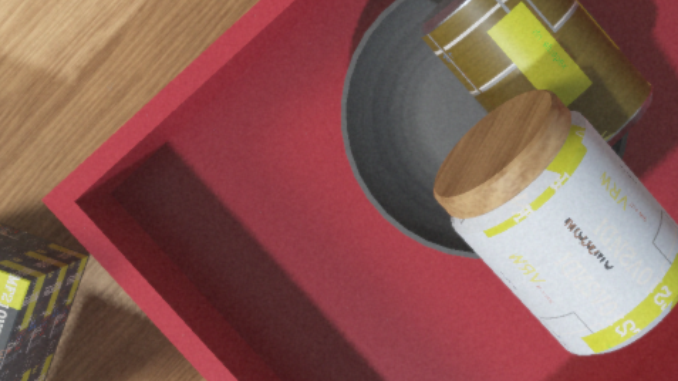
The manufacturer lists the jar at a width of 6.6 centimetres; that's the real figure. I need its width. 6.6 centimetres
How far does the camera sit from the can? 69.6 centimetres
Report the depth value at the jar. 65.1 centimetres
